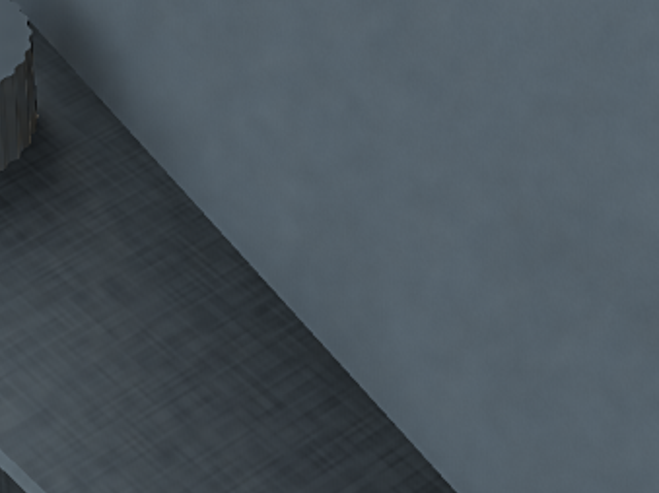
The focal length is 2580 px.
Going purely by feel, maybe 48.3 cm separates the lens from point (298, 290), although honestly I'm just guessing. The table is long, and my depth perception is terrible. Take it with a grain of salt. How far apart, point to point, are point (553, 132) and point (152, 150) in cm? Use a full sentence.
The Euclidean distance from point (553, 132) to point (152, 150) measures 17.4 cm.
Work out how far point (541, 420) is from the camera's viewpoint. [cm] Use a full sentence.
Point (541, 420) has a depth from the camera of 48.3 cm.
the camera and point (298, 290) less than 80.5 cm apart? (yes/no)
Yes.
